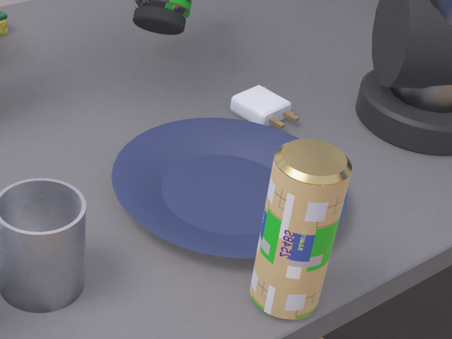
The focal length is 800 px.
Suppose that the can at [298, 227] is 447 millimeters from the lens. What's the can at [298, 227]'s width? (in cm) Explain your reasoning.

Depth = 44.7 cm (given)
Endpoints: (262, 220), (334, 238)
Apparent span = √((334 - 262)² + (238 - 220)²) = 74 px
Physical span = depth · apparent span / focal length = 44.7 · 74 / 800 = 4.1 cm
